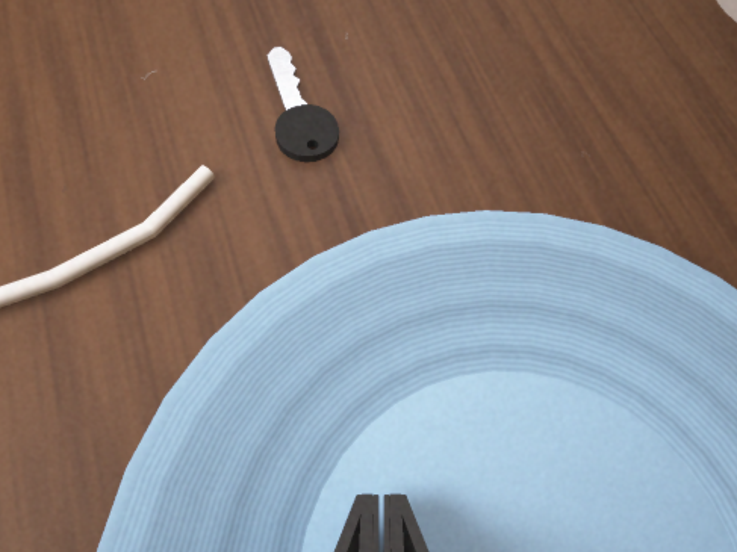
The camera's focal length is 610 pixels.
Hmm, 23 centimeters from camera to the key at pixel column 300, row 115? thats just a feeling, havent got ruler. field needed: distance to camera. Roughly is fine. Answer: 21 centimeters.
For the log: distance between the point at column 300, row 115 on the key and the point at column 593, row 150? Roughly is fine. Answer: 11 centimeters.
